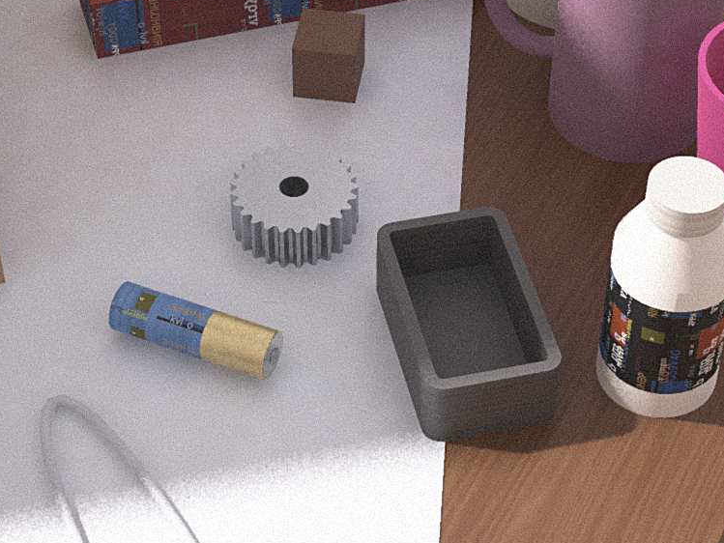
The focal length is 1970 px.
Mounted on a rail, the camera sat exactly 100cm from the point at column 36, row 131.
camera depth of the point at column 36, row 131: 100cm.
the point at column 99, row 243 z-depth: 95cm.
